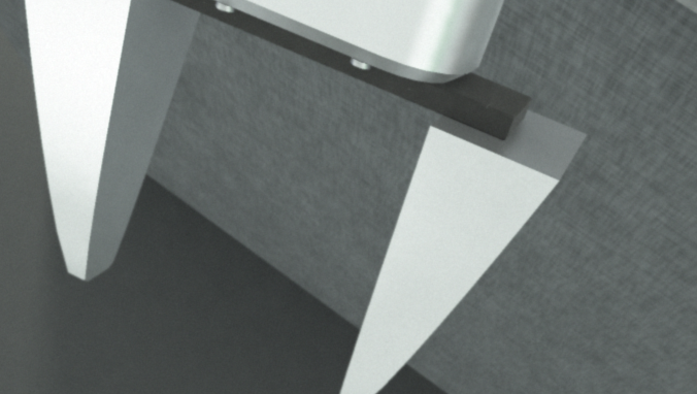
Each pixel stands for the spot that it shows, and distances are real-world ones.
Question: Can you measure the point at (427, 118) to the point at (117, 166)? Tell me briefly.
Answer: I get 241 mm.

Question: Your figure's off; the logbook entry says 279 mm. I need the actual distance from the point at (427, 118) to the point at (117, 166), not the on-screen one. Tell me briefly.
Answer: 279 mm

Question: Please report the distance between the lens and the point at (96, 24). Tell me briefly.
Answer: The depth is 310 mm.

